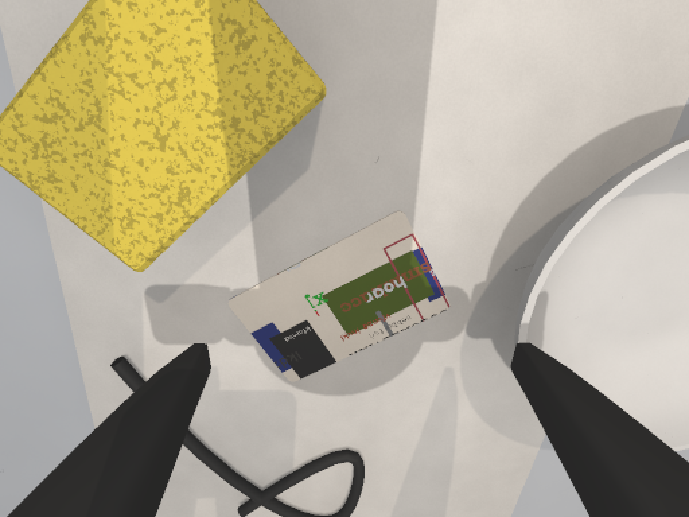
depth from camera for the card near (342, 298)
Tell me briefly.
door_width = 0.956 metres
Its depth is about 0.173 metres.

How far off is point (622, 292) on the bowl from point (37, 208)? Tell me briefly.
My estimate is 0.249 metres.

